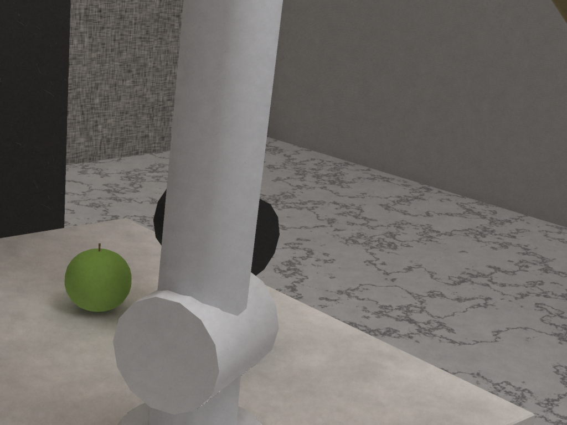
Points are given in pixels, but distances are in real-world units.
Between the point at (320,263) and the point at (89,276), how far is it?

8.5 ft.

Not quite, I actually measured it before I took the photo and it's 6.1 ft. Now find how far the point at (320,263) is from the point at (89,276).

6.1 ft.

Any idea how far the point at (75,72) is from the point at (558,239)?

5.2 ft.

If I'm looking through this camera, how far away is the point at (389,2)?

11.9 ft.

